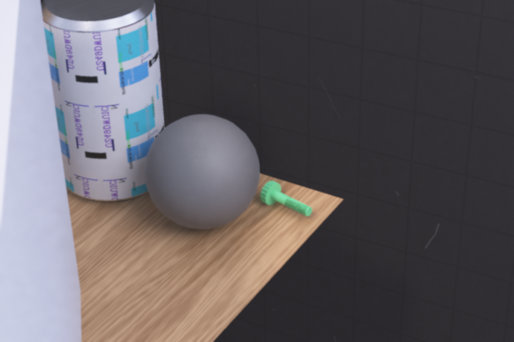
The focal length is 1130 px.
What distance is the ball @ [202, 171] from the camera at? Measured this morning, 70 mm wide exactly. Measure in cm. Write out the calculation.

Real span ≈ 7.0 cm (given)
Edges: (144, 171), (259, 171)
Span in the image = 259 − 144 = 115 px
Depth = focal length × real span / span in the image = 1130 × 7.0 / 115 = 68.8 cm
